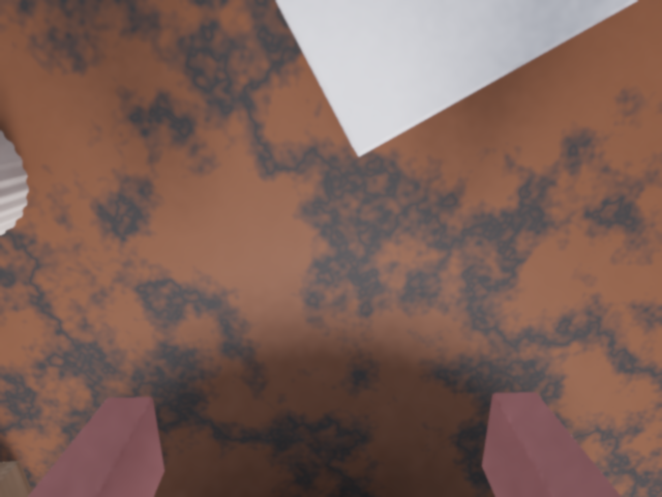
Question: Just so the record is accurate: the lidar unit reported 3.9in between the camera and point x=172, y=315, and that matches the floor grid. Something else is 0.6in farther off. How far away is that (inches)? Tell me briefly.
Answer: That comes to 4.5in.

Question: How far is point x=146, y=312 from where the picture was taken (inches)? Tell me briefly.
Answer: 3.9in from the camera.

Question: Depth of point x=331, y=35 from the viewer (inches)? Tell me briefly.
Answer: It's 2.5in away.

